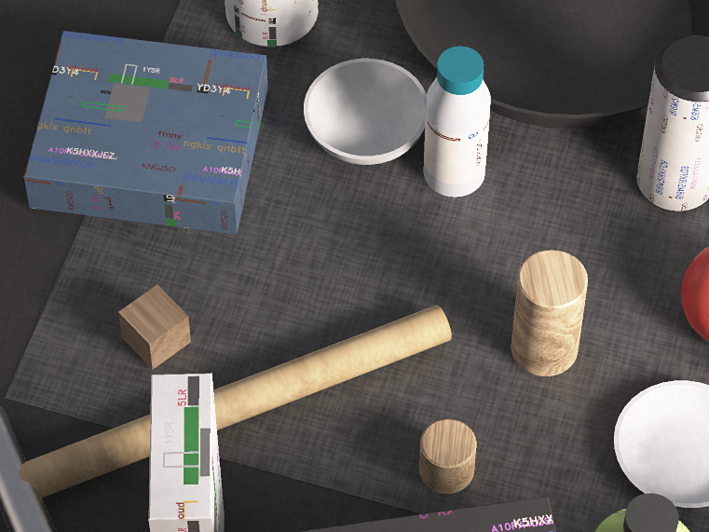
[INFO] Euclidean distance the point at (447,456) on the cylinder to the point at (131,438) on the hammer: 0.2 metres
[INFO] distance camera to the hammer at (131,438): 1.64 metres
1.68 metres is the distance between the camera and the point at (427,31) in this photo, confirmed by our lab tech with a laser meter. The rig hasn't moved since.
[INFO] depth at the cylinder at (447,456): 1.49 metres
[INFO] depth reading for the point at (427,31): 1.68 metres
